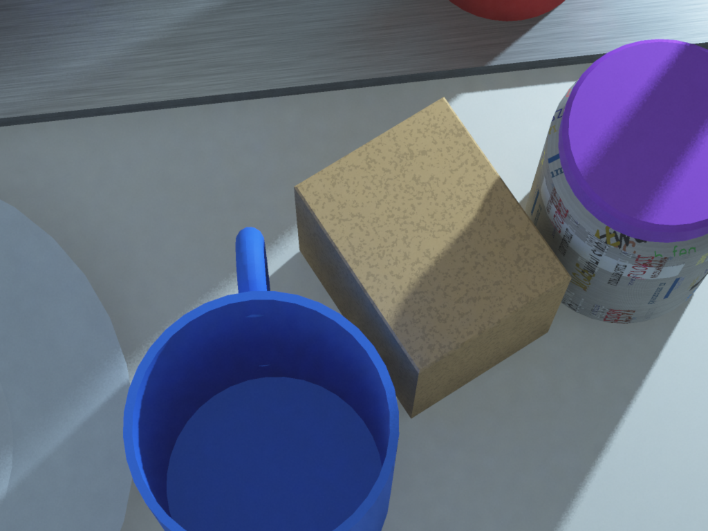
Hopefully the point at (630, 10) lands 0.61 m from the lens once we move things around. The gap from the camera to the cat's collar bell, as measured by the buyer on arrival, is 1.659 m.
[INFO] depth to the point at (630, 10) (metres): 0.72
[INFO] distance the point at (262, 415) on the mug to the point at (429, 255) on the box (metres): 0.105
